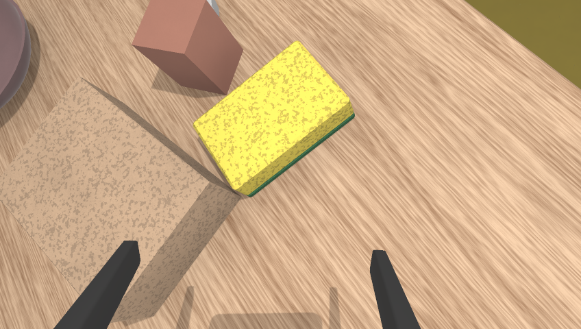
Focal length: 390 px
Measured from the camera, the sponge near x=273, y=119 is 254 millimetres away.
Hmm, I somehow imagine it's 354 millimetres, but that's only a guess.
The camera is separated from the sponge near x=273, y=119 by 254 millimetres.
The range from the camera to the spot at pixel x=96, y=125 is 268 millimetres.
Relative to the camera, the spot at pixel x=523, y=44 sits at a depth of 1185 millimetres.
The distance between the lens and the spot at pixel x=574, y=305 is 207 millimetres.
